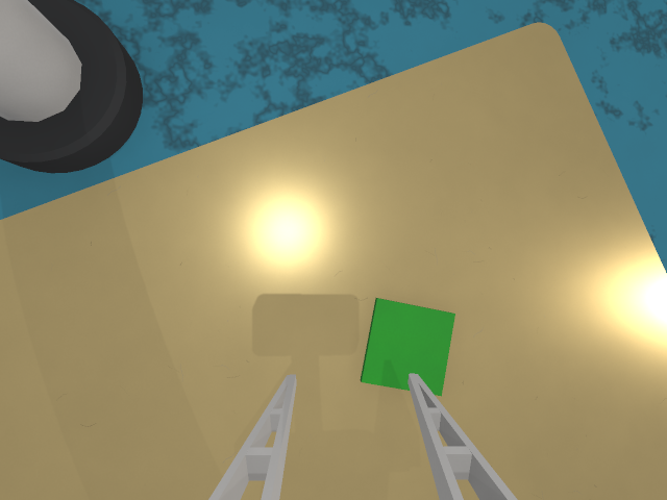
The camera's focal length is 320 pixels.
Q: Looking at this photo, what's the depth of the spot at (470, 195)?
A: 20.4 centimetres
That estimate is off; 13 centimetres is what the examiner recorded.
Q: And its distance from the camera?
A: 13 centimetres
